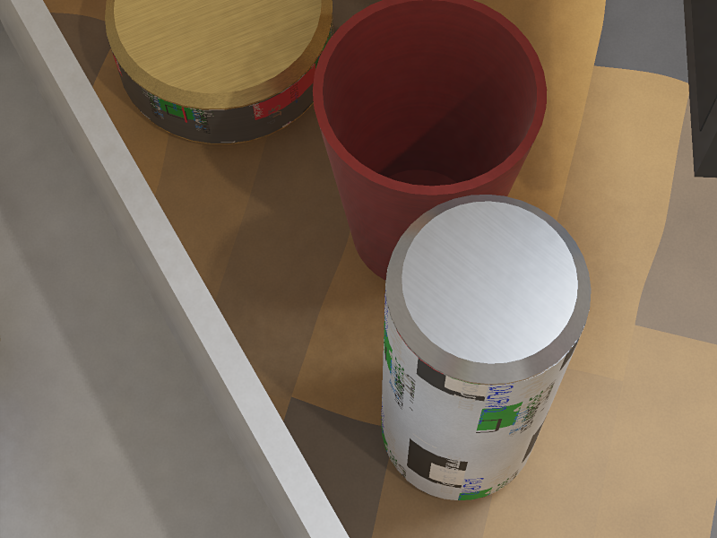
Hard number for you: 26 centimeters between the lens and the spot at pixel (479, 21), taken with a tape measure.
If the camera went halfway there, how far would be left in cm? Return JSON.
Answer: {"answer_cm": 13}
